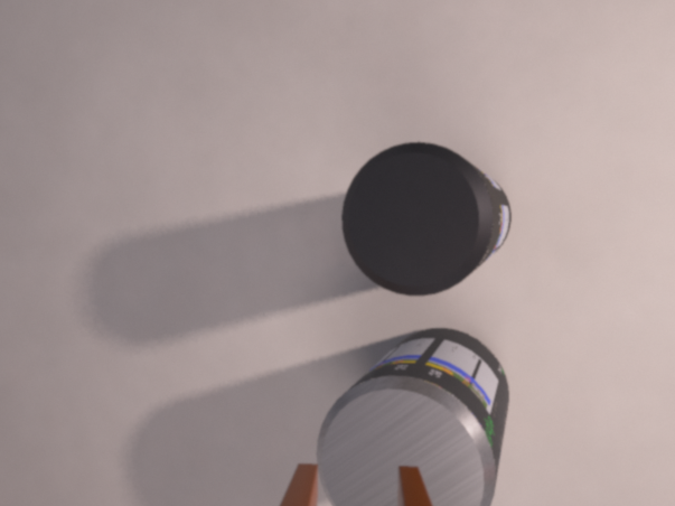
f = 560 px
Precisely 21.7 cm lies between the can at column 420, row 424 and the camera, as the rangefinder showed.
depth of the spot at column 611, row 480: 29.6 cm
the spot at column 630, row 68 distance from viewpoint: 28 cm
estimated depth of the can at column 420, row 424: 21.7 cm
